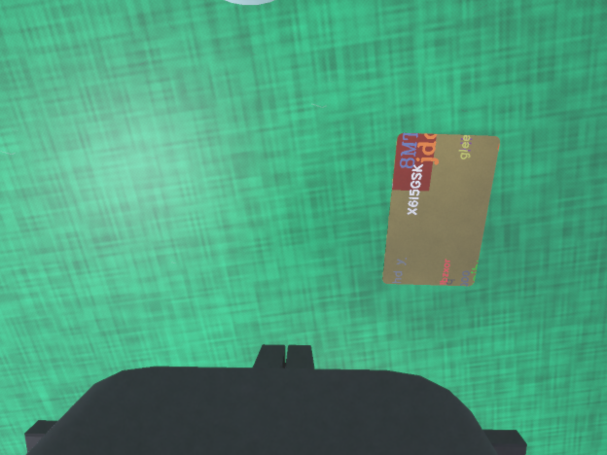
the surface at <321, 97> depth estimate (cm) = 19.2
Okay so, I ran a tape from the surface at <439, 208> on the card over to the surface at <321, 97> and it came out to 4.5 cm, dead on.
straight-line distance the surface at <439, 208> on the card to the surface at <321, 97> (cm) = 4.5
